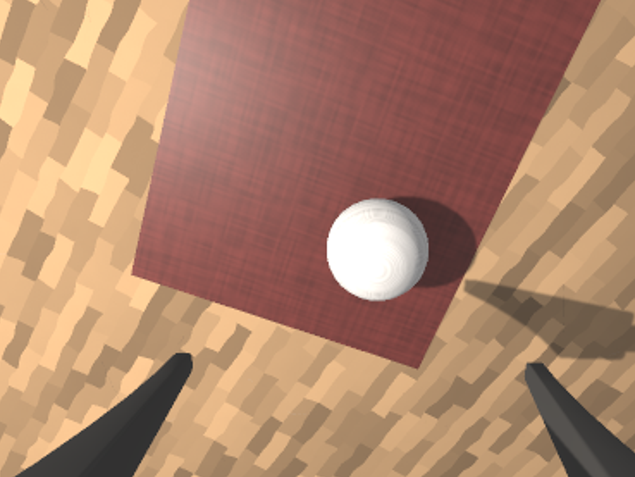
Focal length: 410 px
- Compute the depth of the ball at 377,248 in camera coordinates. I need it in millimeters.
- 201 mm, roughly.
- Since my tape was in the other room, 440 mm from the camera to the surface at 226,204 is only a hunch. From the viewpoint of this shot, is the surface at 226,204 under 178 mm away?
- No
